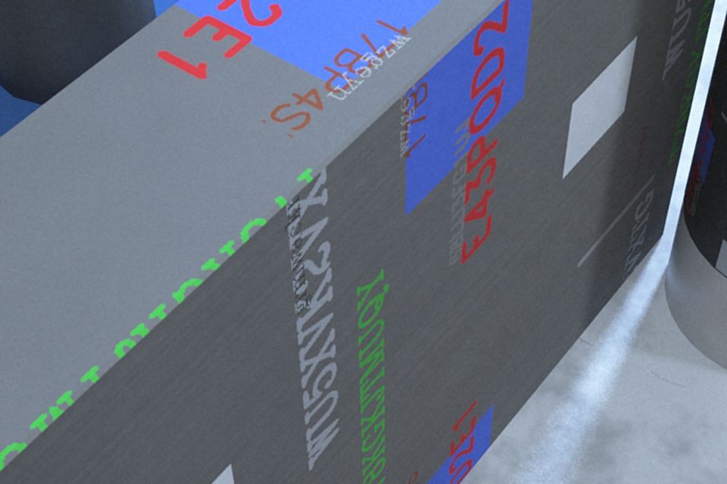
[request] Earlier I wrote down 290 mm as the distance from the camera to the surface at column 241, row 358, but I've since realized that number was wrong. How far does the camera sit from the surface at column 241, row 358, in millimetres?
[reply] 262 mm.
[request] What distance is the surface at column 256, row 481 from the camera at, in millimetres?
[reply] 294 mm.
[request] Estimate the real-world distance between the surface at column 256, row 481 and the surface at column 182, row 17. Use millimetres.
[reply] 99 mm.
